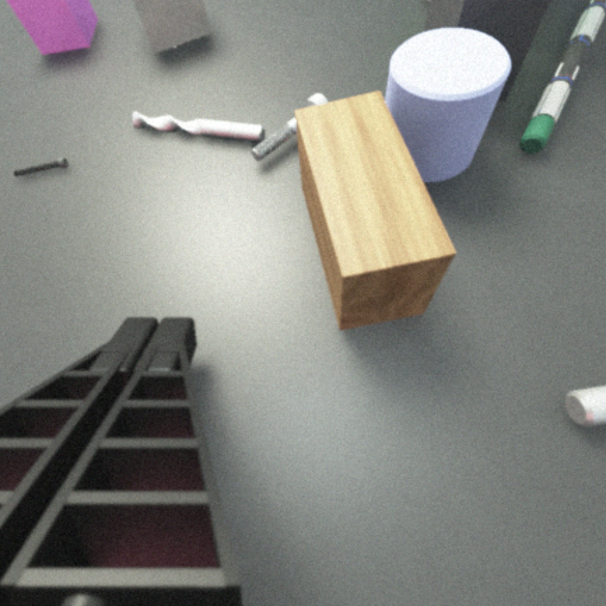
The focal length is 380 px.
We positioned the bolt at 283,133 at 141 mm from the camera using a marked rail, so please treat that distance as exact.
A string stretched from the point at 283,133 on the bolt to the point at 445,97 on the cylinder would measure 59 mm.
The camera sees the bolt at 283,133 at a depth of 141 mm.
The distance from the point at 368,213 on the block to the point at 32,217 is 132 mm.
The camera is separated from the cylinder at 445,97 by 106 mm.
